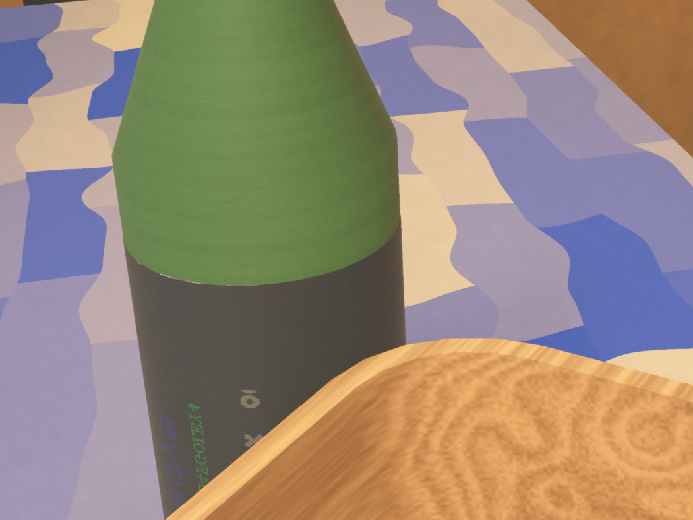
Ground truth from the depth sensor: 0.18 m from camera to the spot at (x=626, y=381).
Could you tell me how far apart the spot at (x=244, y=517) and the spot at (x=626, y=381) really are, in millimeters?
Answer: Straight line: 56 mm.
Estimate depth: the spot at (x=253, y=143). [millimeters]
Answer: It's 194 mm away.
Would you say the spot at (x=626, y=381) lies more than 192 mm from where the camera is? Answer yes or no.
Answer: no
